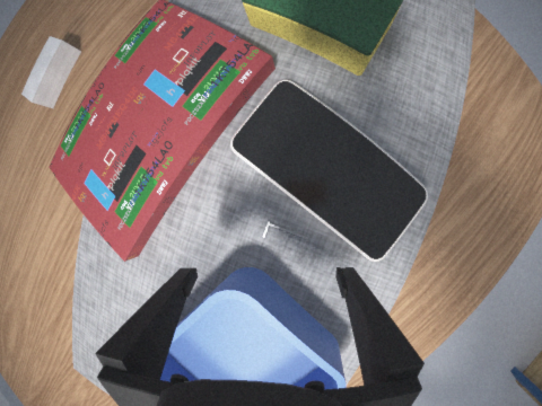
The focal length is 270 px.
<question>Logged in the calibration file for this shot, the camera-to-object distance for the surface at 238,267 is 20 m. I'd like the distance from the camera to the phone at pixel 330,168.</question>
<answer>roughly 18.2 cm</answer>
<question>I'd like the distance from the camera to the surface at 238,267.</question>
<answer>It looks closer to 20.2 cm, so I'd double-check that 20 m.</answer>
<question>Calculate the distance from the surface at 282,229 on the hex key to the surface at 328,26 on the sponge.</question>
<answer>roughly 14.6 cm</answer>
